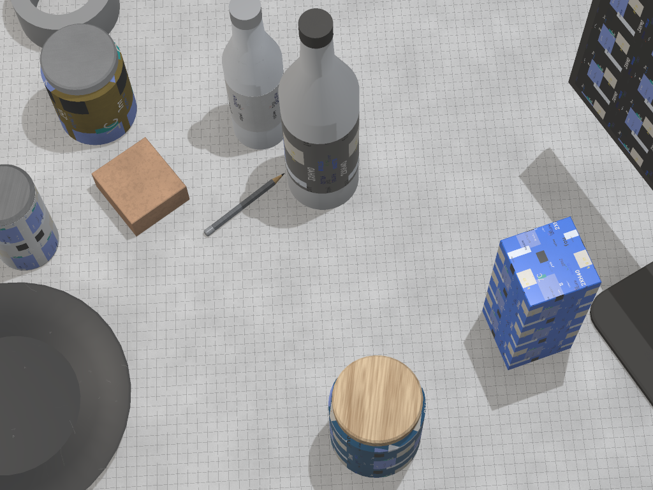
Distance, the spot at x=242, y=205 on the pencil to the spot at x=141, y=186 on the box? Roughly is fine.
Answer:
0.1 m
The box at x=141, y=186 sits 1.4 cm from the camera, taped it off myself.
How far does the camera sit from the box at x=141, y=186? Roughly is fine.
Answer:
It looks closer to 1.4 m, so I'd double-check that 1.4 cm.
